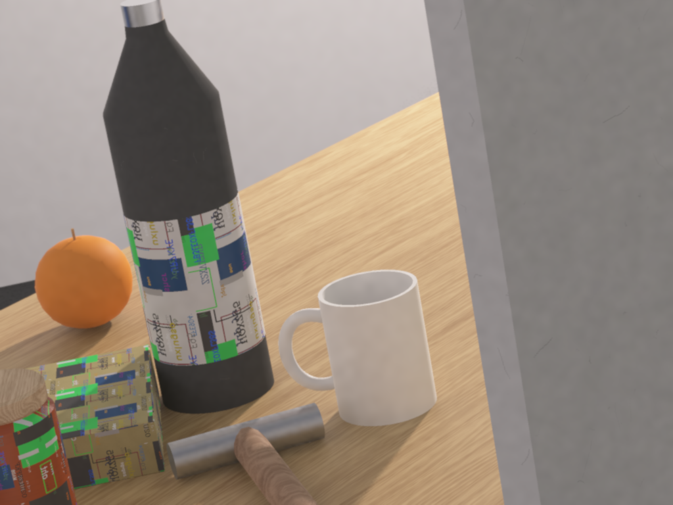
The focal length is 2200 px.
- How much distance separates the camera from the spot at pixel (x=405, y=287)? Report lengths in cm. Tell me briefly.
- Estimated at 160.8 cm.
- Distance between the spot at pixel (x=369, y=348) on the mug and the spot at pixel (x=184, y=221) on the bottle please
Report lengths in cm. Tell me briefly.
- Looks like 17 cm.
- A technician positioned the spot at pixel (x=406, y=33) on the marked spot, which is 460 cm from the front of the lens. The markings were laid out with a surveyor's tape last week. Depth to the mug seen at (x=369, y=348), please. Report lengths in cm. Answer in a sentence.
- The camera is 154.9 cm from the mug seen at (x=369, y=348).
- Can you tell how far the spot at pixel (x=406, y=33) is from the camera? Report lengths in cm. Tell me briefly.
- Depth: 460 cm.
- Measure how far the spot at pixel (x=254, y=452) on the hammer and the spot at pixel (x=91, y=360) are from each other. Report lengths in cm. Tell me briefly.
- Straight line: 23 cm.
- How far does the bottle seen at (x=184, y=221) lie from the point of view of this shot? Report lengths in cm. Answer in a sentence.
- It's 159.8 cm away.
